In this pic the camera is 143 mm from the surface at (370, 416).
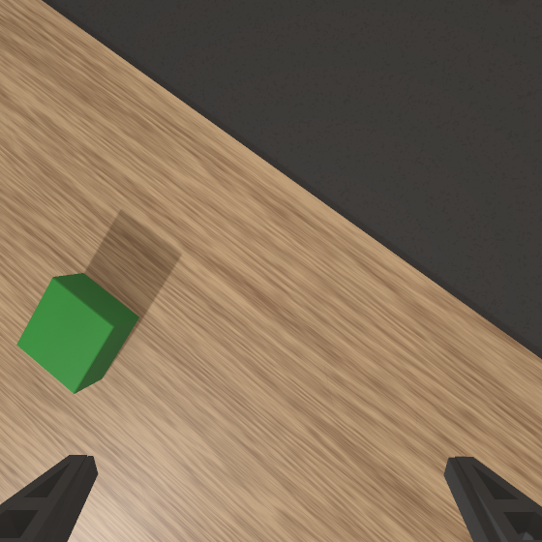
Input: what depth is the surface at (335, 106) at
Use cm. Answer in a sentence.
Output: The camera is separated from the surface at (335, 106) by 13.8cm.
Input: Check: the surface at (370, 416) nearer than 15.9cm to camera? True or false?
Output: True.
